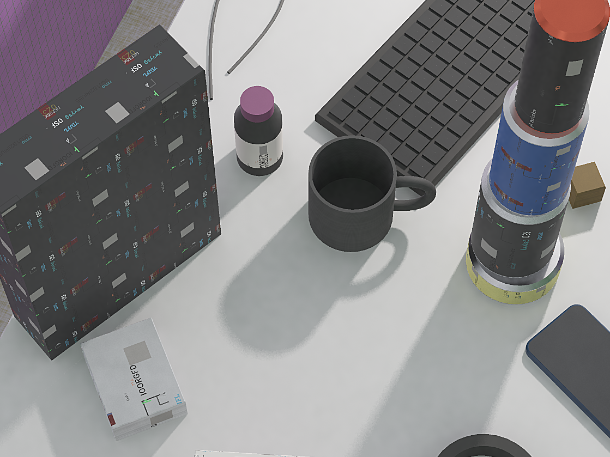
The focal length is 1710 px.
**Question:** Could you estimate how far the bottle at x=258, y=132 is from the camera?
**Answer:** 151.7 centimeters.

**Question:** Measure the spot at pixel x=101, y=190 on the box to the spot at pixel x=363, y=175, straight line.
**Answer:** 31.7 centimeters.

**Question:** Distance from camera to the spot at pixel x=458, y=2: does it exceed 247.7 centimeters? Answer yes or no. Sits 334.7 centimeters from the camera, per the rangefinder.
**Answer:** Yes.

